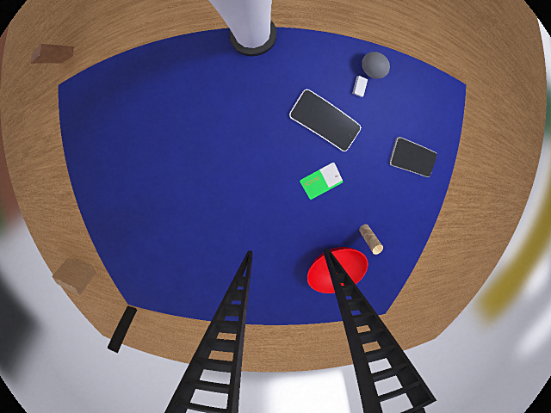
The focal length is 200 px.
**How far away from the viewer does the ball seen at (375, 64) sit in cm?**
27.1

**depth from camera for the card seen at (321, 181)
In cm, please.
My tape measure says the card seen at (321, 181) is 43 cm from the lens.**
43

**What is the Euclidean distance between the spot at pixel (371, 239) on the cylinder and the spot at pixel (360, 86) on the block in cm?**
33.8

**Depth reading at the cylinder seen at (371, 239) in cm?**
43.2

